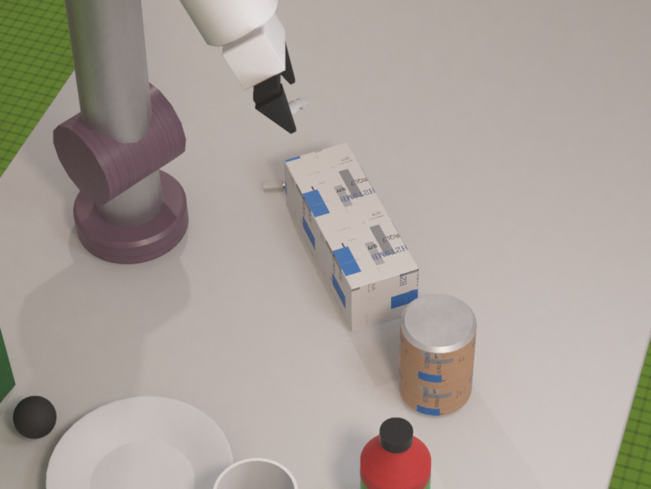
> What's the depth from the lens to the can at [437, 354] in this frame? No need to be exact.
The camera is 1.5 metres from the can at [437, 354].
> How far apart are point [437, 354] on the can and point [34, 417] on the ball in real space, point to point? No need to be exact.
Straight line: 0.4 metres.
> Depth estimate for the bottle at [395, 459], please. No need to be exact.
Roughly 1.4 metres from the viewpoint.
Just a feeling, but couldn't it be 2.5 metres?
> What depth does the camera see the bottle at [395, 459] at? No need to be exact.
About 1.4 metres from the camera.
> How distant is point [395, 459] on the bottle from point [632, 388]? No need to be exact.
The distance is about 0.3 metres.
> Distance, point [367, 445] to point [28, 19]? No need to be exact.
About 2.2 metres, straight-line.
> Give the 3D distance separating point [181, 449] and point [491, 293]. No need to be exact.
My estimate is 0.4 metres.
